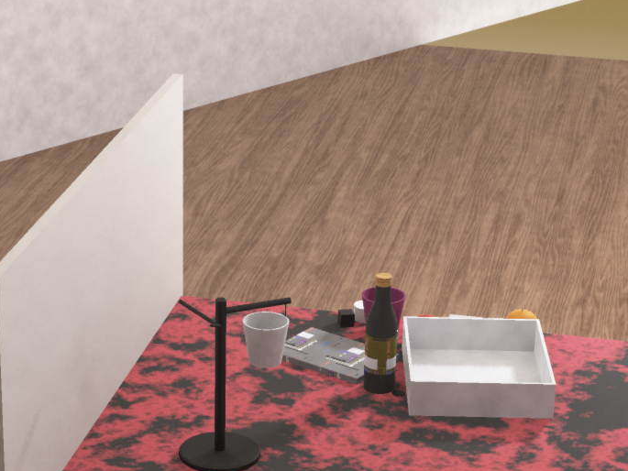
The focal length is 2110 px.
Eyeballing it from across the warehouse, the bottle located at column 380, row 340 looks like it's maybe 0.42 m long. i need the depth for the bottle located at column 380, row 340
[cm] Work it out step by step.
Real size: about 23.7 cm
Edges: (378, 393), (383, 273)
Size in the image = sqrt((383 - 378)^2 + (393 - 273)^2) = 120 px
Depth = focal length * real size / size in the image = 2110 * 23.7 / 120 = 416.7 cm
